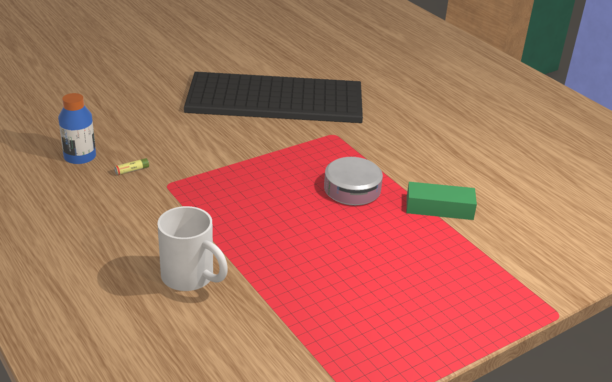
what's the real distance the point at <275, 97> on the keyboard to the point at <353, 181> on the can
29.9 cm
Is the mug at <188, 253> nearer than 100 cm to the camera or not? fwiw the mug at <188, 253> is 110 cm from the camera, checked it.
no
